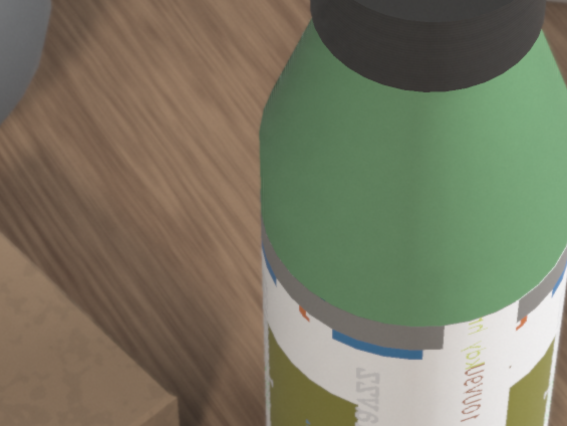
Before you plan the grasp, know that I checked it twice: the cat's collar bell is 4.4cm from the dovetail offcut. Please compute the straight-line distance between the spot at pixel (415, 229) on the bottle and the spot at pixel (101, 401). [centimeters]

I get 8.9cm.

